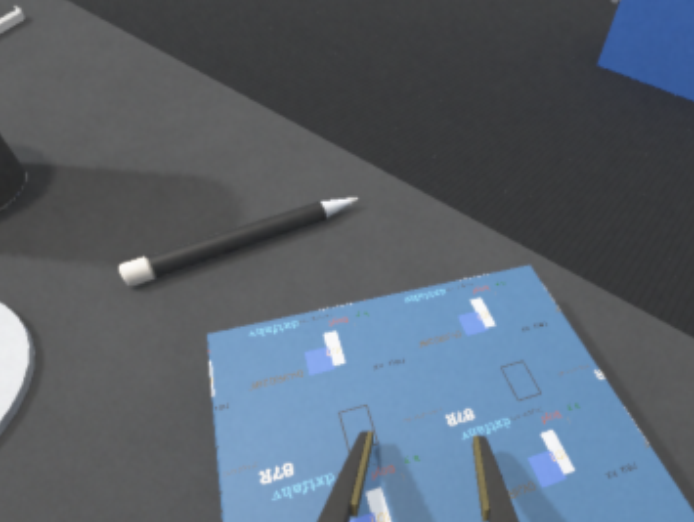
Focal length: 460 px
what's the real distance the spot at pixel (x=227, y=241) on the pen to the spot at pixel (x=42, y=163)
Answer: 133 millimetres
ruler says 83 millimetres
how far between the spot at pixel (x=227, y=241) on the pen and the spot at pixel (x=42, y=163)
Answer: 83 millimetres
